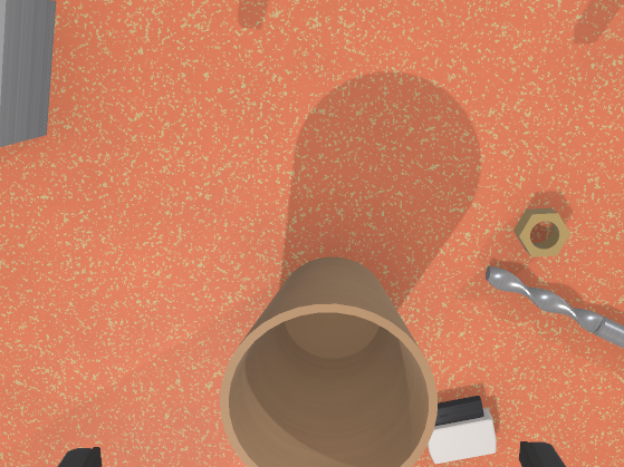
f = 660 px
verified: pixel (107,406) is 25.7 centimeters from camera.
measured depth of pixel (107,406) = 25.7 centimeters.
